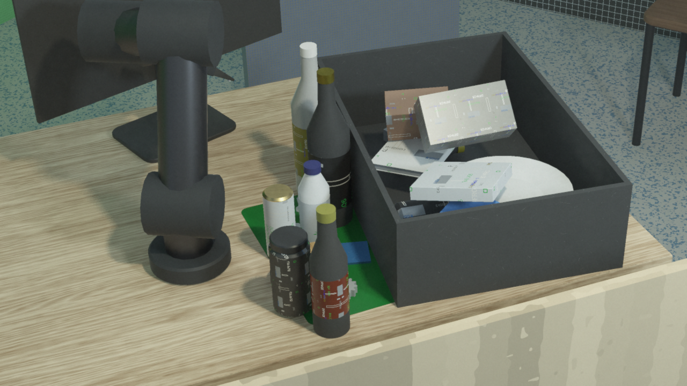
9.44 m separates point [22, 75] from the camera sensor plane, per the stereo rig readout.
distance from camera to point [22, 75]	9.44 m
